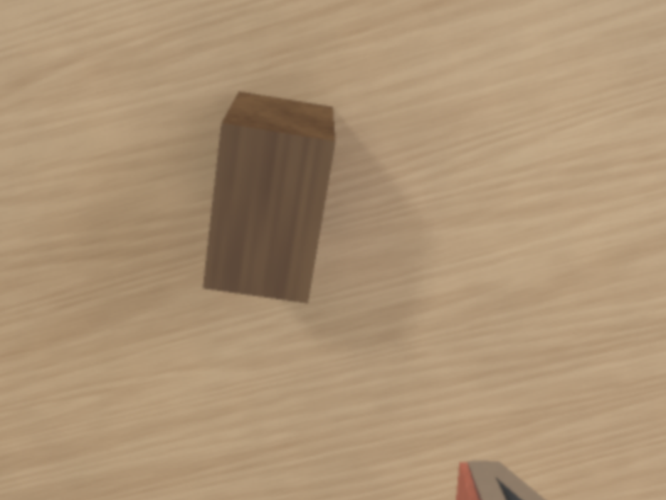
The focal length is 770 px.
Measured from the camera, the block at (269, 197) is 153 mm away.
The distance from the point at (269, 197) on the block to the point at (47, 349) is 88 mm.
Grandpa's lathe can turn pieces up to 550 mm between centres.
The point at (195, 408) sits 210 mm from the camera.
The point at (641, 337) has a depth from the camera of 204 mm.
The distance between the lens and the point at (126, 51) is 175 mm.
